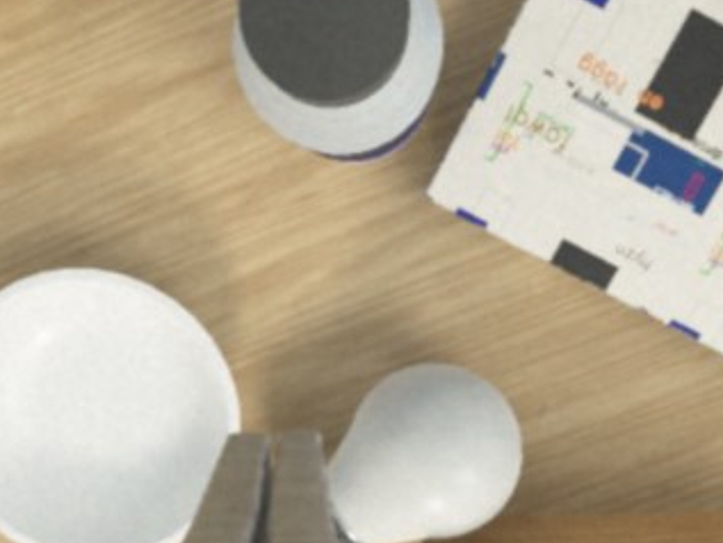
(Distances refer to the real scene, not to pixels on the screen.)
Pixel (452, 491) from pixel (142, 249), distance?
~12cm
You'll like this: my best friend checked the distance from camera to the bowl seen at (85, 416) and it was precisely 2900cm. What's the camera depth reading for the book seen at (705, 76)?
~21.4cm
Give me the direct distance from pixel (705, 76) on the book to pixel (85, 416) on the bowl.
~20.5cm
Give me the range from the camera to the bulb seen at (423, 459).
~20.3cm
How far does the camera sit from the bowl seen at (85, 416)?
2900cm can't be right. It looks like about 25.2cm.
